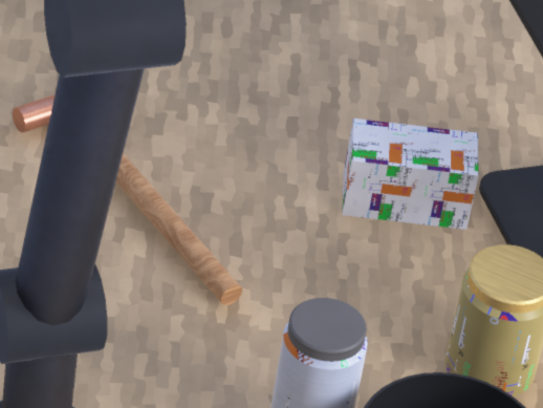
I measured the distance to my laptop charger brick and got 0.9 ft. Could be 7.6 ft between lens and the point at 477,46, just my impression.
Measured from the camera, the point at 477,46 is 10.2 ft away.
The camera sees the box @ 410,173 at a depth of 9.3 ft.
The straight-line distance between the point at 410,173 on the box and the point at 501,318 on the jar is 0.8 ft.
